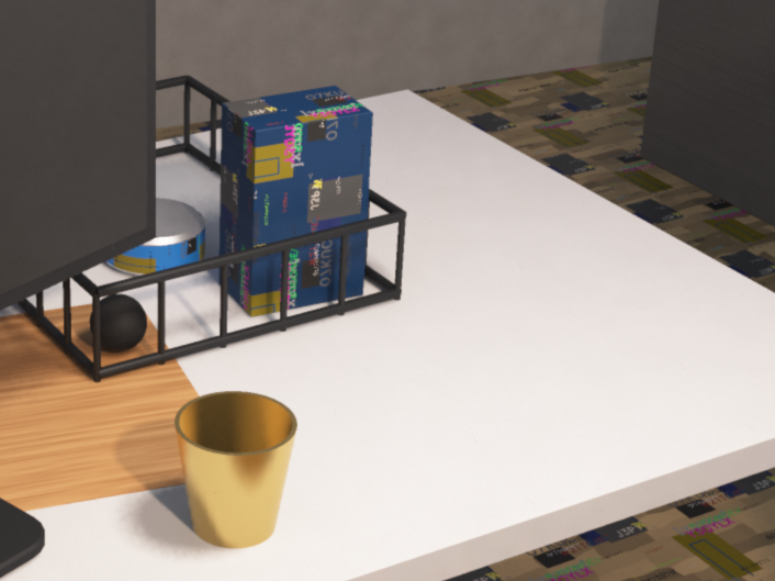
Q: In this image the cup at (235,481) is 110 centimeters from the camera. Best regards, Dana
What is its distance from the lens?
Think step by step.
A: Depth = 110.0 cm (your figure)
So the depth is 110.0 cm.
